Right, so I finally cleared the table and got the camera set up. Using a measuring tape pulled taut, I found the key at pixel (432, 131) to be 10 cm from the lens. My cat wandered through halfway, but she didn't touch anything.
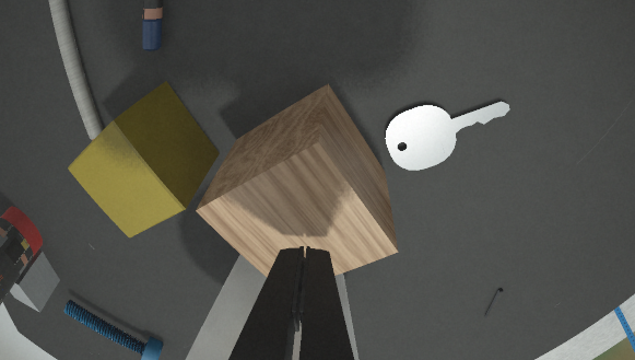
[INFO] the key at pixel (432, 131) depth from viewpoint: 10 cm
